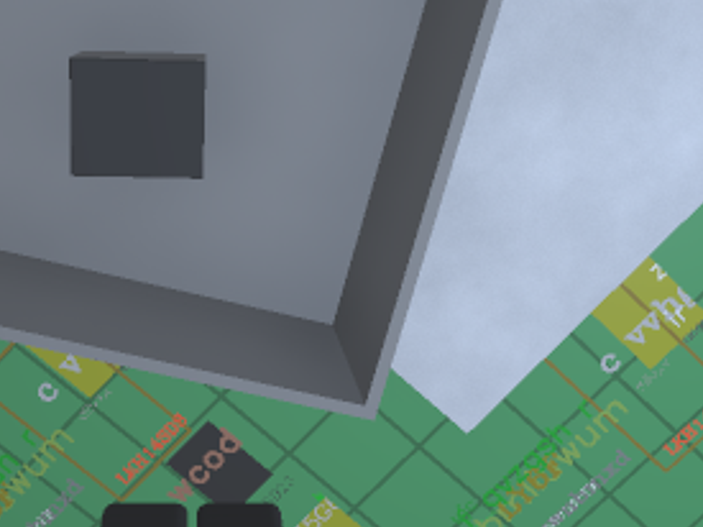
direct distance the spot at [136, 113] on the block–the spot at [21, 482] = 17cm
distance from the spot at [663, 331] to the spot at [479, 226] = 9cm
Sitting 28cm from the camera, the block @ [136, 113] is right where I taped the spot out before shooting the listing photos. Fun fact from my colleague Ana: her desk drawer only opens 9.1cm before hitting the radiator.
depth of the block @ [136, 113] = 28cm
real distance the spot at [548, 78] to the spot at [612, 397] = 13cm
